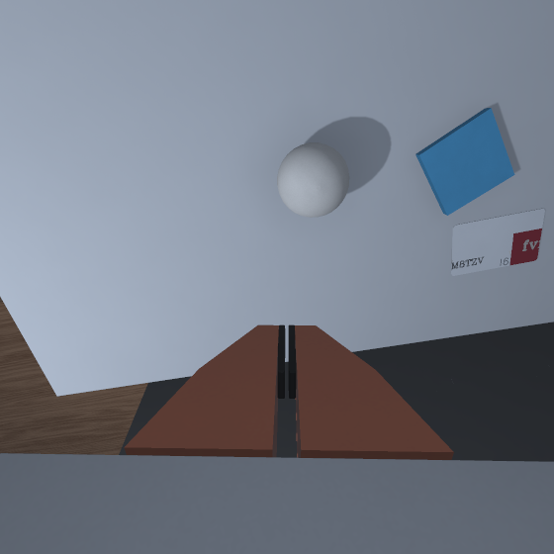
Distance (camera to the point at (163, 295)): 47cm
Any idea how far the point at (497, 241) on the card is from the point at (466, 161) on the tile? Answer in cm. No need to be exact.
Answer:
Straight line: 13cm.
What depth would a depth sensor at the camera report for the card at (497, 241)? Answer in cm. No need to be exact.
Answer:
46cm.
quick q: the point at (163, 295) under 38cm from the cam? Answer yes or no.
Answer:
No
